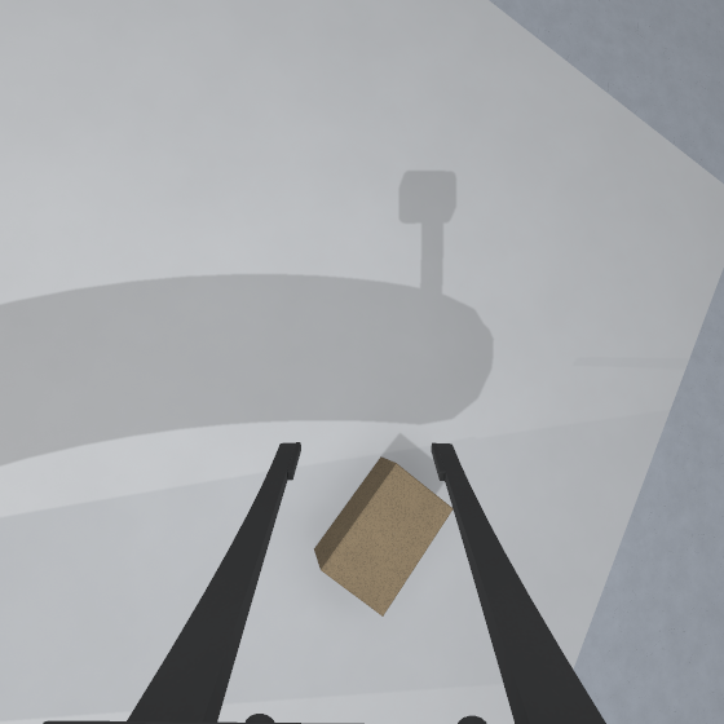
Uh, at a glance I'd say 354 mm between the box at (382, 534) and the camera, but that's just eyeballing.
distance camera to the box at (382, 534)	255 mm
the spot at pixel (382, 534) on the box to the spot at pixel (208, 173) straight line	275 mm
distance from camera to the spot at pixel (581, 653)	1048 mm
